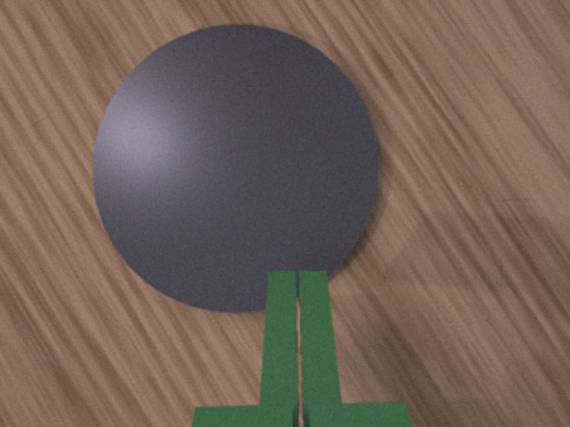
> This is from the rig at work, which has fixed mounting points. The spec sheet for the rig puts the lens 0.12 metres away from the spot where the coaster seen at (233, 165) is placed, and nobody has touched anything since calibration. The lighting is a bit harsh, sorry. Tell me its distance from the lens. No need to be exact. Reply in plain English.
It's 0.12 metres, as stated.
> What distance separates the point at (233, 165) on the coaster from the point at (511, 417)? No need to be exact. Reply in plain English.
0.09 metres
